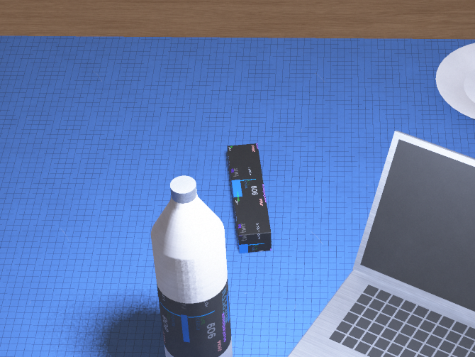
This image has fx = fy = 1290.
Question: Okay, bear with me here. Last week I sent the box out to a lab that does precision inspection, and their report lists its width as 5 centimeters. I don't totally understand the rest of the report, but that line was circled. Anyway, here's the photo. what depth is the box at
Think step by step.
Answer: Actual span ≈ 5.0 cm, as given
Endpoints: (232, 200), (265, 196)
Span in pixels = √((265 - 232)² + (200 - 196)²) = 33 px
Depth = focal length · actual span / span in pixels = 1290 · 5.0 / 33 = 195.5 cm
